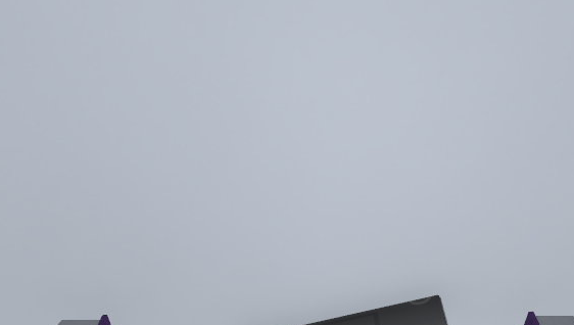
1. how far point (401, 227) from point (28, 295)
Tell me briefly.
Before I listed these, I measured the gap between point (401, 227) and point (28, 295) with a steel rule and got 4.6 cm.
It comes to 4.6 cm.
